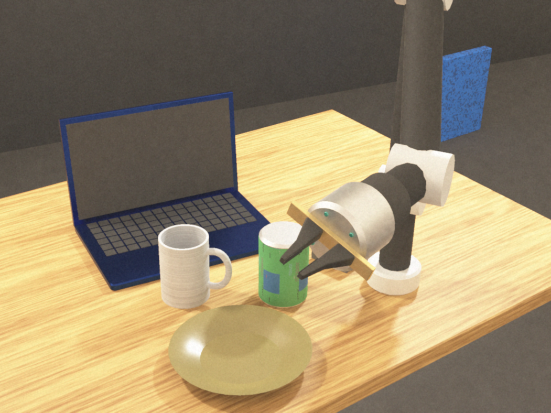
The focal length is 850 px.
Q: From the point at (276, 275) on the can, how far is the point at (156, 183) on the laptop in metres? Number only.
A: 0.353
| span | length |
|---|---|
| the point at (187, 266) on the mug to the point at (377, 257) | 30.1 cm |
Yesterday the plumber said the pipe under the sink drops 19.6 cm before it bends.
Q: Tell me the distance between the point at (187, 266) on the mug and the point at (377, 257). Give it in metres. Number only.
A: 0.301
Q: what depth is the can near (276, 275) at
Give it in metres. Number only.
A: 1.215
